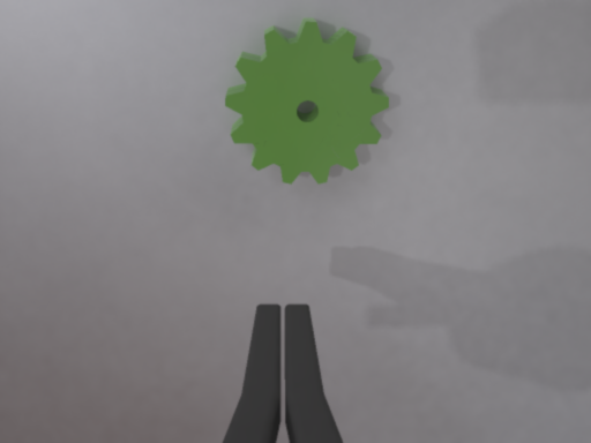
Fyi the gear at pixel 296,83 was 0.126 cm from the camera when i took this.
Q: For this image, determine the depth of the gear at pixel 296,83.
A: That 0.126 cm doesn't fit this picture. I'd estimate 0.126 m.
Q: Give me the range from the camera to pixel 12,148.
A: Estimated at 0.142 m.
